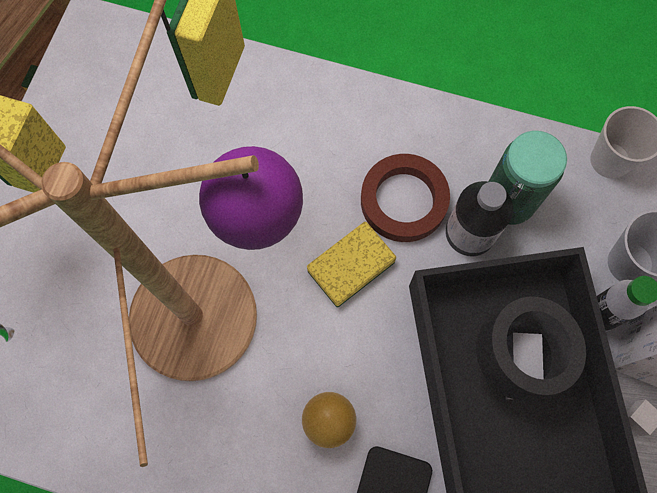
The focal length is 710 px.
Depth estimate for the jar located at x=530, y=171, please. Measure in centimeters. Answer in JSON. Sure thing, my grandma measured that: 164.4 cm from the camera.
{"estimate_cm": 164.4}

